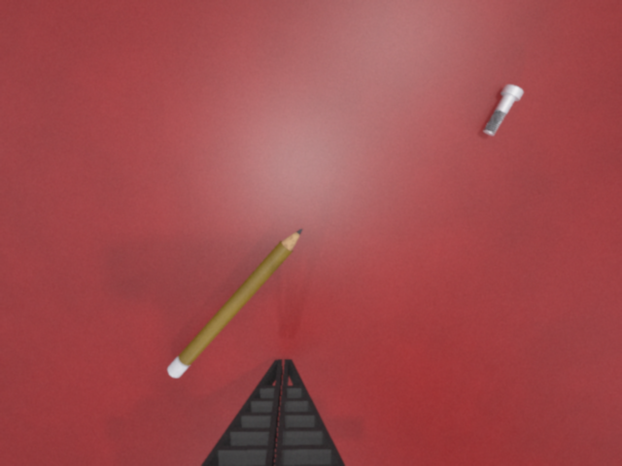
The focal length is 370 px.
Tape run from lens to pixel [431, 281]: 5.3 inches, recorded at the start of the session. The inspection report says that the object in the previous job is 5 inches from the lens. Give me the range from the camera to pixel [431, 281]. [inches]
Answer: 5.3 inches
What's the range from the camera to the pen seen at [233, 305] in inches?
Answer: 5.2 inches
